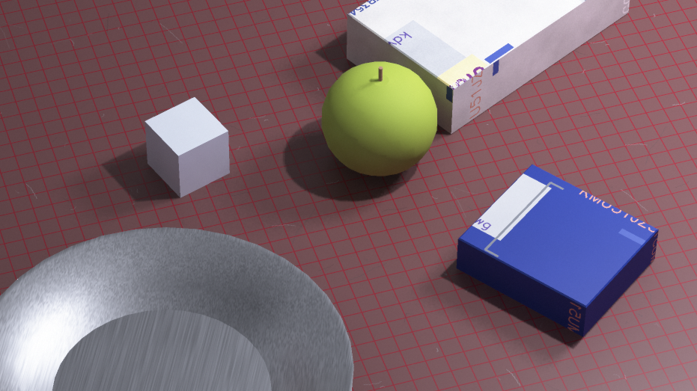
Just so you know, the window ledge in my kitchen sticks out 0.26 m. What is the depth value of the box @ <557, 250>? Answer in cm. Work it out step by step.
Physical size ≈ 9.6 cm
Endpoints: (486, 210), (628, 287)
Apparent size = √((628 − 486)² + (287 − 210)²) = 162 px
Focal length ≈ 2820 px
Distance from the camera = focal length × physical size ÷ apparent size = 2820 × 9.6 ÷ 162 = 167.1 cm
